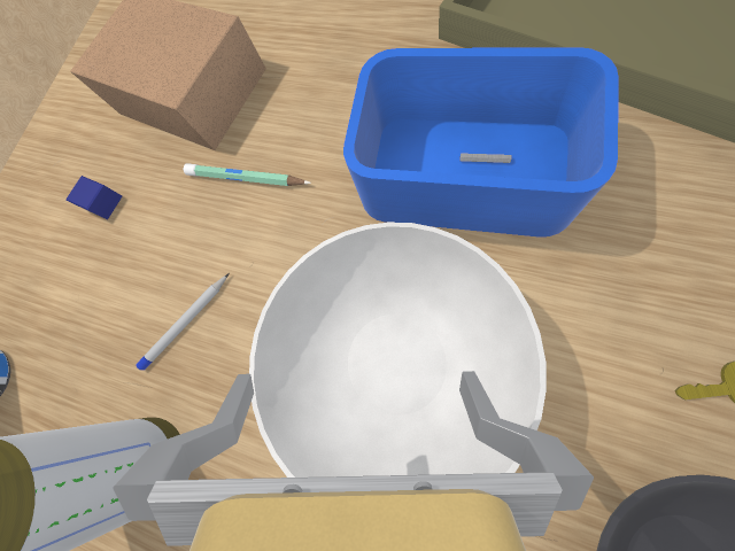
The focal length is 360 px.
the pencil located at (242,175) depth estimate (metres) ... 0.313
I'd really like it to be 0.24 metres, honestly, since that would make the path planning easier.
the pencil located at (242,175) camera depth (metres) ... 0.313
